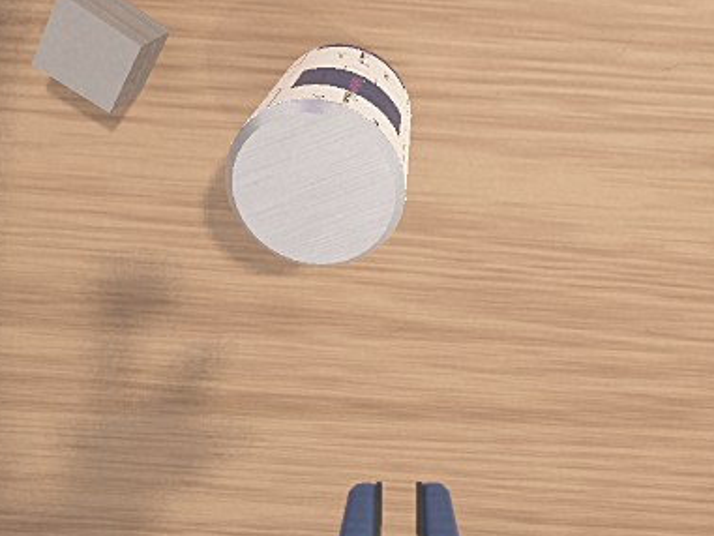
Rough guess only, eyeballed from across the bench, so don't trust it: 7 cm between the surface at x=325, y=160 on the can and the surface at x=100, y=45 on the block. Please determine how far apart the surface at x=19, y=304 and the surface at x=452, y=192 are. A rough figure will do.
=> Approx. 30 cm
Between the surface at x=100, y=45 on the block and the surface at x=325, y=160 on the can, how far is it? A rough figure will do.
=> Approx. 14 cm
